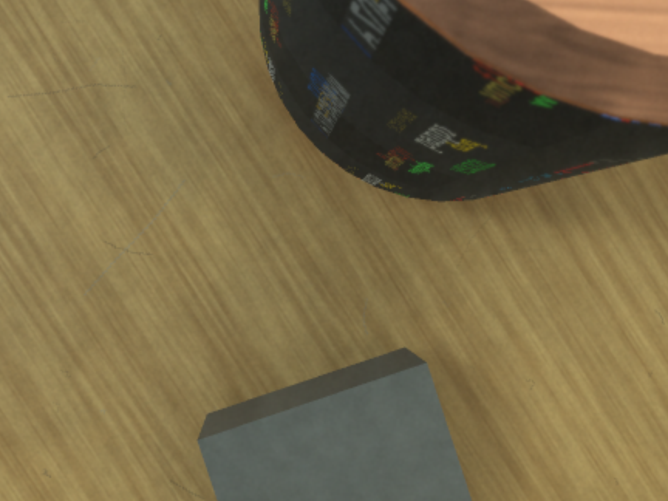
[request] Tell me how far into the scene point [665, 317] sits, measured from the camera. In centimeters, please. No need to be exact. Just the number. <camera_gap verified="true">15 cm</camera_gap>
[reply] 15
